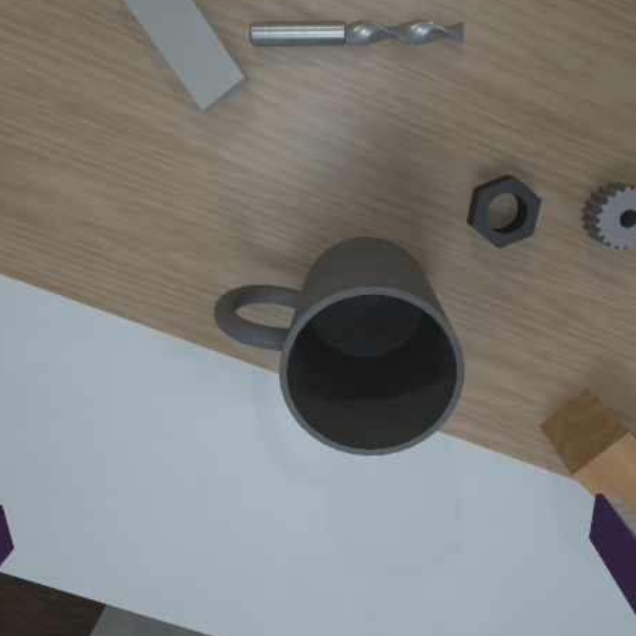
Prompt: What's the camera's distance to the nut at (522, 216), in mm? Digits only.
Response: 283

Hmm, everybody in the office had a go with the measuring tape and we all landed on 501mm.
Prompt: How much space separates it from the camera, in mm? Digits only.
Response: 501

